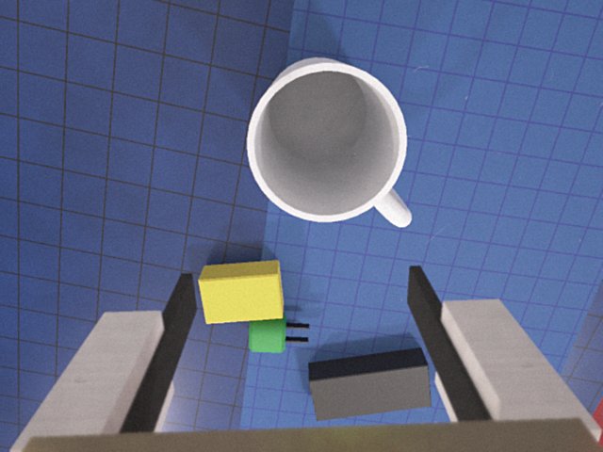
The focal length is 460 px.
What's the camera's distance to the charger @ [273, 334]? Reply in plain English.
Roughly 34 centimeters from the viewpoint.
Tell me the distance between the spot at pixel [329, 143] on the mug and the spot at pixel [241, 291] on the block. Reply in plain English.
Straight line: 12 centimeters.
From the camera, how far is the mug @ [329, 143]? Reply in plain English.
Roughly 31 centimeters from the viewpoint.
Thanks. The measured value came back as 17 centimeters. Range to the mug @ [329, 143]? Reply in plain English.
It's 17 centimeters.
